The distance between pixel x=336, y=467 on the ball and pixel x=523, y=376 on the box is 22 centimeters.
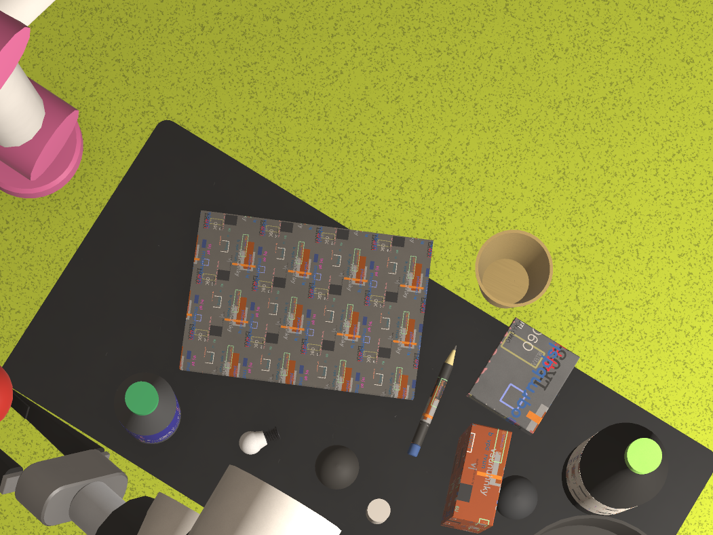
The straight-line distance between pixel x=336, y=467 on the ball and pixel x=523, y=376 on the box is 22 centimeters.
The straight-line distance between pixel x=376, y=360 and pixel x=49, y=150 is 41 centimeters.
